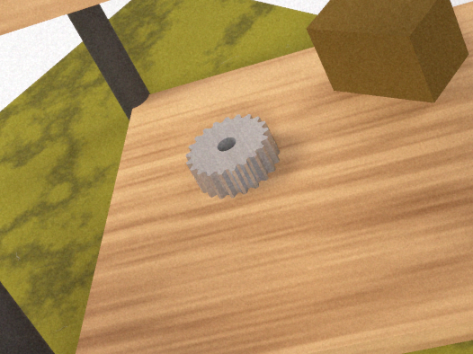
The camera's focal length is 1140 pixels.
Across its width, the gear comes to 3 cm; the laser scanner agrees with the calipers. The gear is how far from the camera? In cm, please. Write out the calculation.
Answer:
True span ≈ 3.0 cm (from the question)
Edges: (194, 177), (272, 135)
Span in the image = √((272 - 194)² + (177 - 135)²) = 89 px
Depth = focal length × true span / span in the image = 1140 × 3.0 / 89 = 38.4 cm
